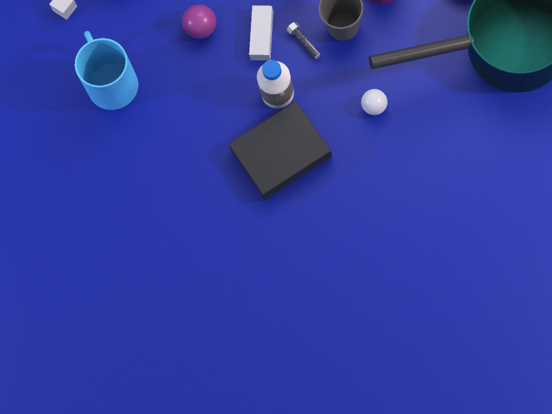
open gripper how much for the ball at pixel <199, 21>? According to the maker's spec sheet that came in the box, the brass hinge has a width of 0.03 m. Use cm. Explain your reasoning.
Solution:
Depth ~ 284.0 cm
Edge pixels: (182, 21), (215, 21)
Apparent span = 215 - 182 = 33 px
Focal length ~ 1720 px
Actual span = depth * apparent span / focal length = 284.0 * 33 / 1720 = 5.4 cm
